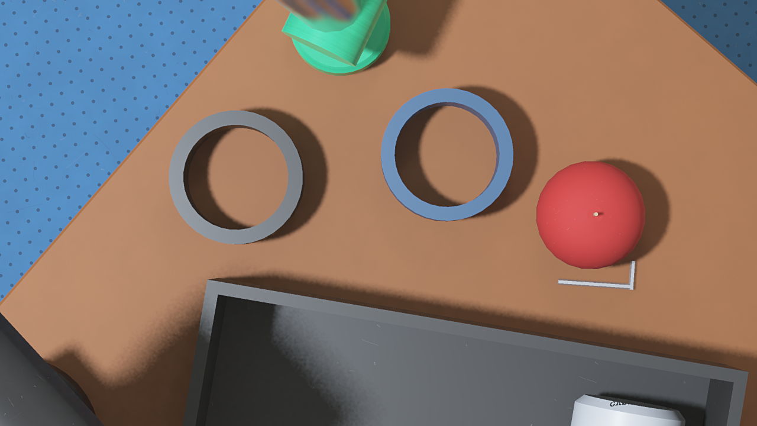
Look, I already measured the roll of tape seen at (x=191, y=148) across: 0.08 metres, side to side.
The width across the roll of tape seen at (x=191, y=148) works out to 0.08 metres.
